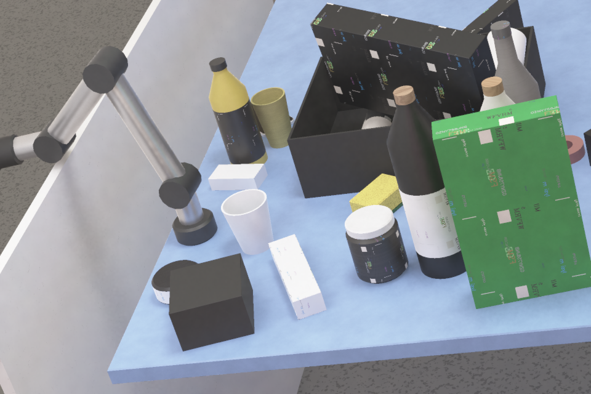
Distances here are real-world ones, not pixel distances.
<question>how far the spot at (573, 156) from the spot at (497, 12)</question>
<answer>0.5 meters</answer>
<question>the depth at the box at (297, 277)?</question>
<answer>2.5 meters</answer>
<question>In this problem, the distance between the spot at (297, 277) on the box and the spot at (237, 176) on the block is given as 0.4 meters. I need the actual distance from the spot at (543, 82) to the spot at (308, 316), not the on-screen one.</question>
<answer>0.7 meters</answer>
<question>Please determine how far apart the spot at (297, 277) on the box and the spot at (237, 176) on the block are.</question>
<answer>0.4 meters</answer>
